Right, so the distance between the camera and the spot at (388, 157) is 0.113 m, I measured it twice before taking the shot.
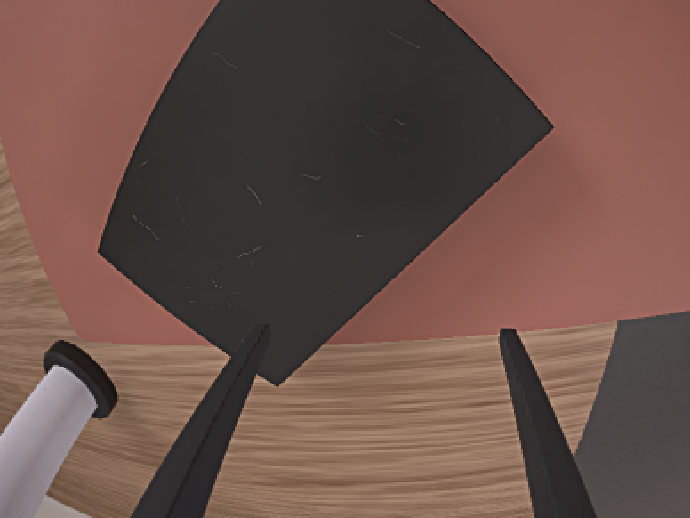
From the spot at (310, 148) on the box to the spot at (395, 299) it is 0.078 m.
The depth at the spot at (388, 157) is 0.113 m.
